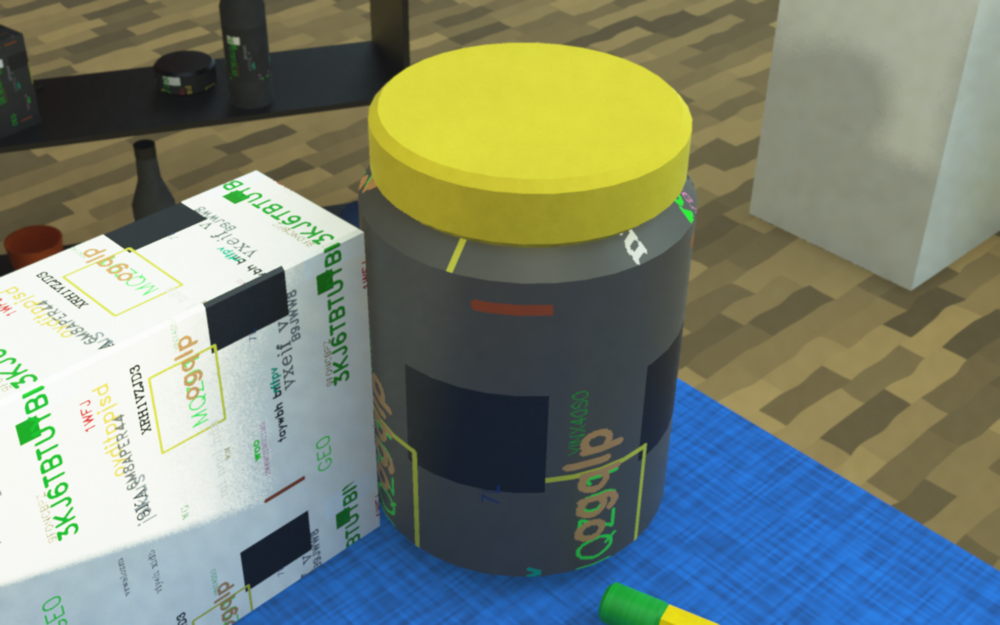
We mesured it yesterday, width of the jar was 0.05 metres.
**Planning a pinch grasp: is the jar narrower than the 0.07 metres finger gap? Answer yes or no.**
Yes.

